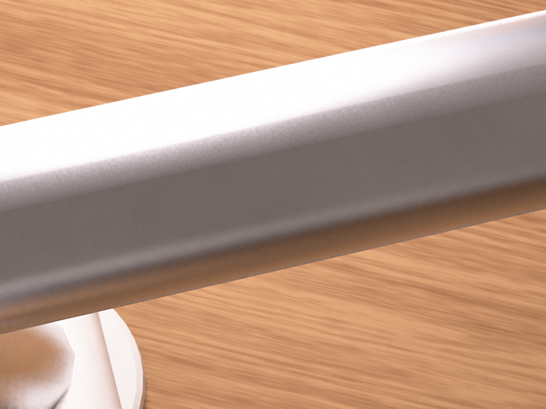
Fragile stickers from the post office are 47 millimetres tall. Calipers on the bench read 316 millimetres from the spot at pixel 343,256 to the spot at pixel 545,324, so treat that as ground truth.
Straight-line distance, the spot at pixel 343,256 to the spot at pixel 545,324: 316 millimetres.
